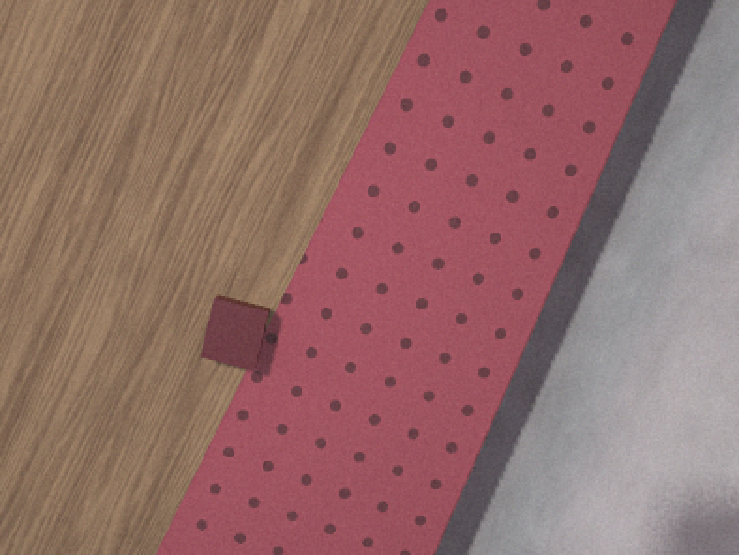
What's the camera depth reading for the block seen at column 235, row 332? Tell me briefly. Somewhere near 14.5 inches.
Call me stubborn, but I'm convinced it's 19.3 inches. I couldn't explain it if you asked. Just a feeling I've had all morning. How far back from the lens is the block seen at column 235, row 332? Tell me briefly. Close to 14.5 inches.
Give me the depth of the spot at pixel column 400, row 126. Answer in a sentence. Its depth is about 15.1 inches.
